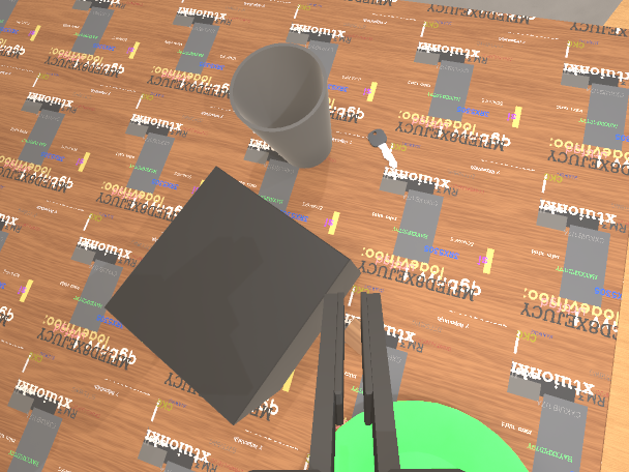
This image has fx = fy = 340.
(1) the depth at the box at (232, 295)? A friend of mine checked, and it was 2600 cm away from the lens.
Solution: I think there's been a mix-up: it looks like 24.2 cm, not 2600 cm.
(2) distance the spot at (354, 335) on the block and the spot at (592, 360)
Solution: 20.4 cm.
